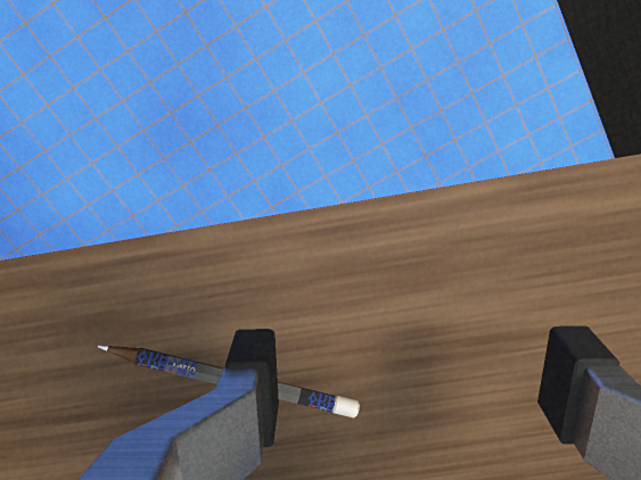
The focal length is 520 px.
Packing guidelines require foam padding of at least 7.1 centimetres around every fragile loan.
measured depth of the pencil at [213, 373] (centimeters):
22.8
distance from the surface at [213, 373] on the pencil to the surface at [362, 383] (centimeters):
6.8
